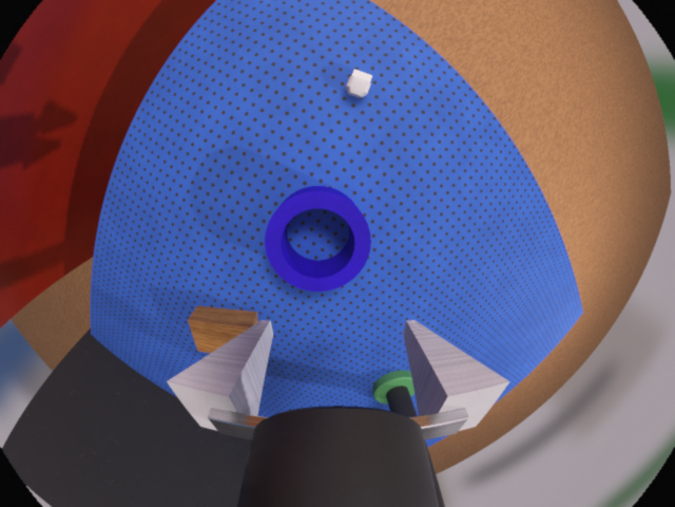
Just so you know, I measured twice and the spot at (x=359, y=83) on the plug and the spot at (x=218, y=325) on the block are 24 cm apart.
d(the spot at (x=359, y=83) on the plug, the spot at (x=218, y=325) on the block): 24 cm
